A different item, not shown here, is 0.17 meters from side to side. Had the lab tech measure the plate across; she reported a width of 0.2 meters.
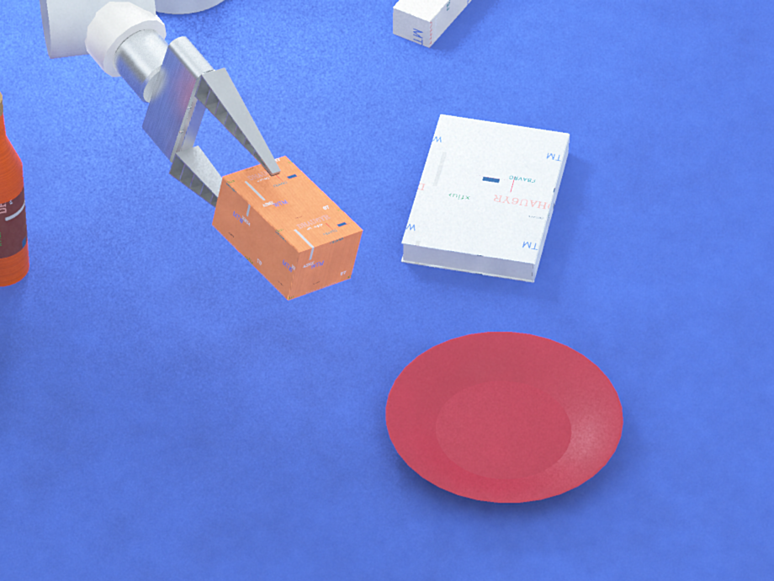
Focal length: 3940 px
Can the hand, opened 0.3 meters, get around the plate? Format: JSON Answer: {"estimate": true}
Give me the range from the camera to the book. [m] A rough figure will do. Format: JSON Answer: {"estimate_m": 3.5}
